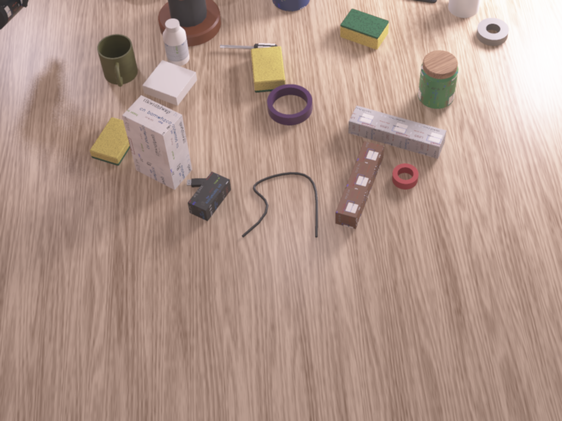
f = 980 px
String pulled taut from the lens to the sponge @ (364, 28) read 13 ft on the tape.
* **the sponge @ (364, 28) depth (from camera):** 13 ft
